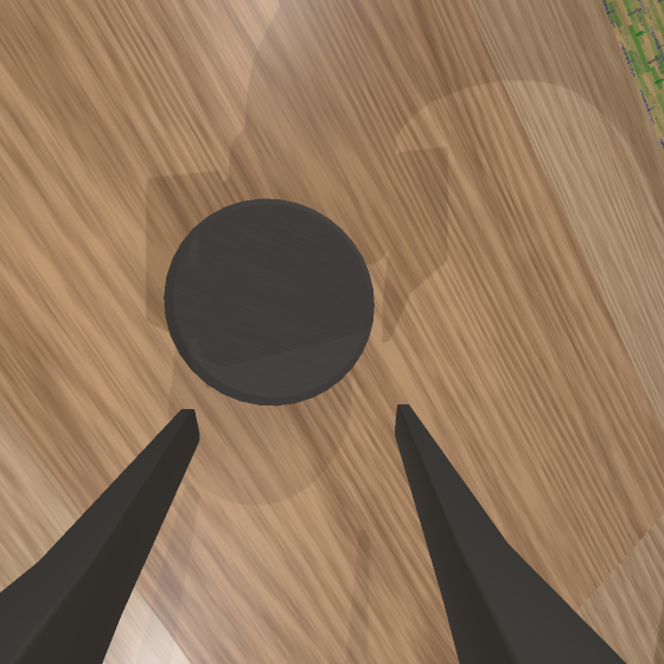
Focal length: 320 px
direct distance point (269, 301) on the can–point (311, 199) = 7 cm
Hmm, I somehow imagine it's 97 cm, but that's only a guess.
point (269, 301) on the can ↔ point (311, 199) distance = 7 cm
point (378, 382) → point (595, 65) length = 27 cm
